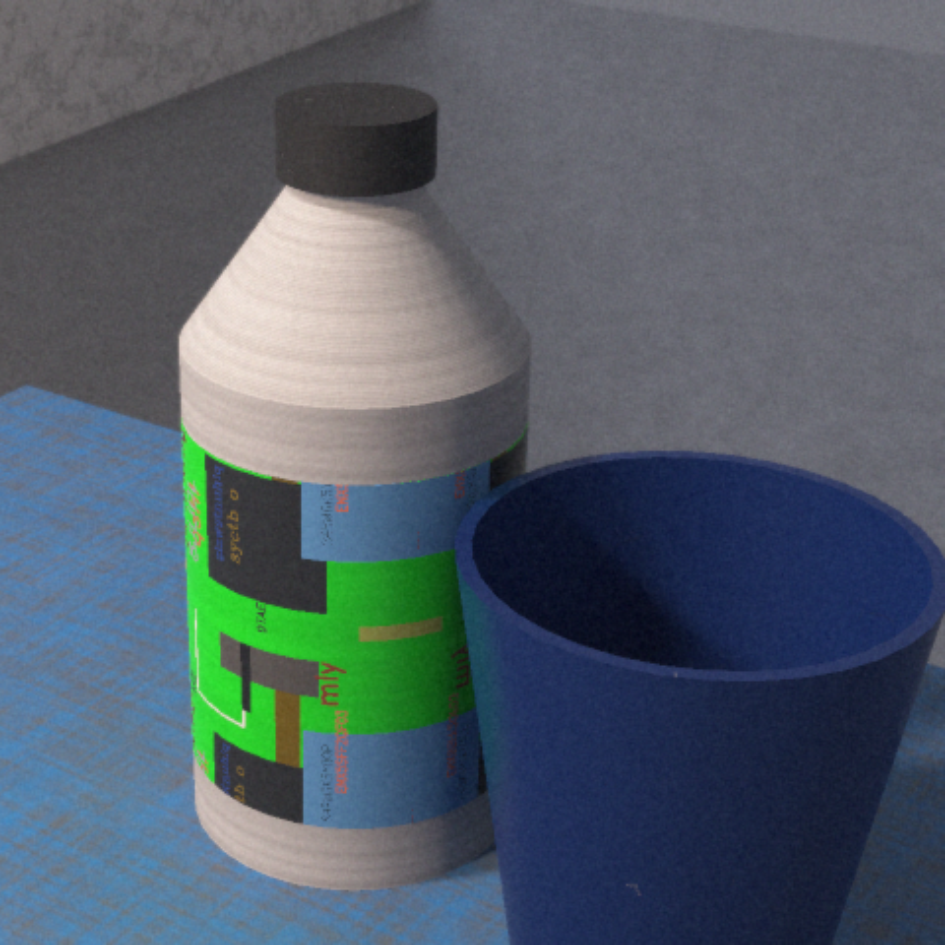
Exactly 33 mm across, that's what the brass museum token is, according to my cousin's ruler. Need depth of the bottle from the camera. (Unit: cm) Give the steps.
Real size ≈ 6.1 cm
Opposite edges: (184, 486), (499, 486)
Apparent size = 499 - 184 = 315 px
Focal length ≈ 2020 px
Depth = focal length · real size / apparent size = 2020 · 6.1 / 315 = 39.1 cm
